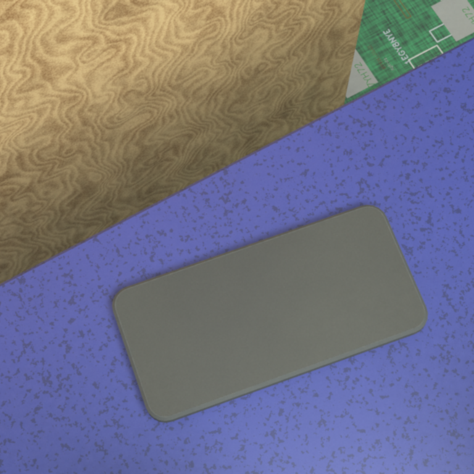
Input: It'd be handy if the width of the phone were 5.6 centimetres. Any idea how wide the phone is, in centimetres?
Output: 7.4
